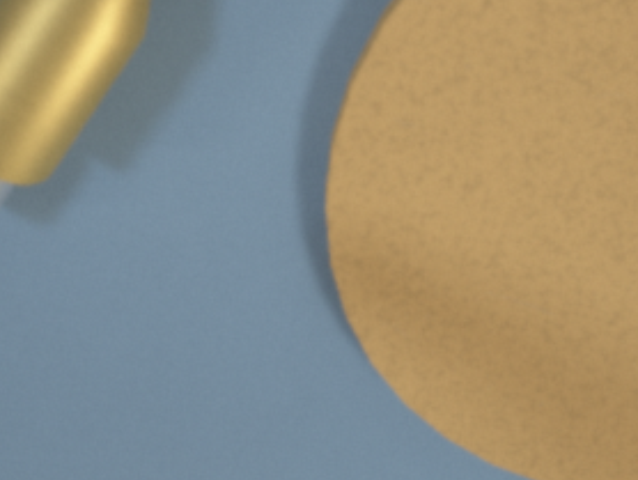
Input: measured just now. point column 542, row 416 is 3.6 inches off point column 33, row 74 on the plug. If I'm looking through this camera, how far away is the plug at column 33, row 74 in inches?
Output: 4.2 inches
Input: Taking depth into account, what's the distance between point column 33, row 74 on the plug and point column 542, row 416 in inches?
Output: 3.6 inches
